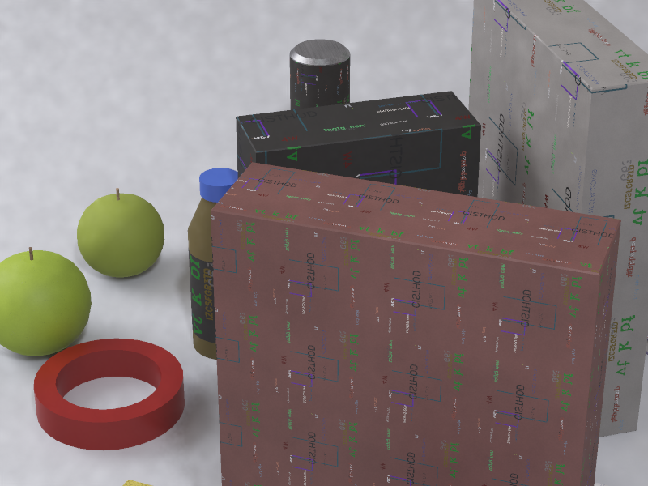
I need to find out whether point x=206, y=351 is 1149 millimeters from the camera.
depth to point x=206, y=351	1220 millimeters.
